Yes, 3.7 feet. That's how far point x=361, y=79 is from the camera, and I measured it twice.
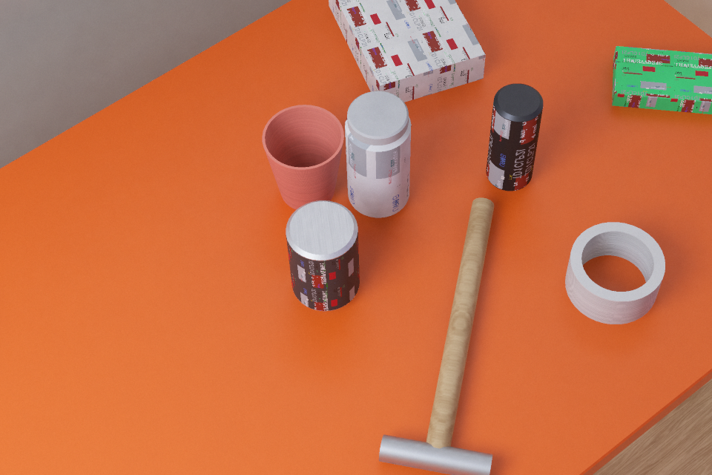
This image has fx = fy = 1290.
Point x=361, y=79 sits 3.7 feet from the camera.
